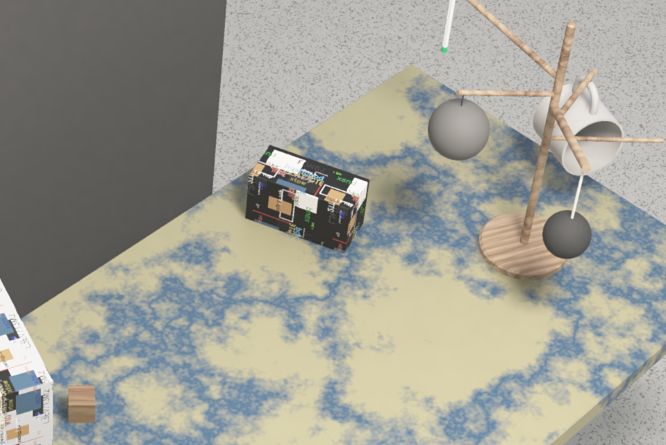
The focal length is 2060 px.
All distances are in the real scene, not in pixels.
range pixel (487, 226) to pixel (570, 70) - 4.3 feet
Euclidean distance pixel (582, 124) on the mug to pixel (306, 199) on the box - 1.2 feet
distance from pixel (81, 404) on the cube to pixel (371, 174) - 1.9 feet
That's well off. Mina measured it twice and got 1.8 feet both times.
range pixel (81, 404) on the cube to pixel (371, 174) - 1.8 feet
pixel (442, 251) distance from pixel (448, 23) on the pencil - 0.9 feet
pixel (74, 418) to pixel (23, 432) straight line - 0.6 feet
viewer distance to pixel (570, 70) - 12.3 feet
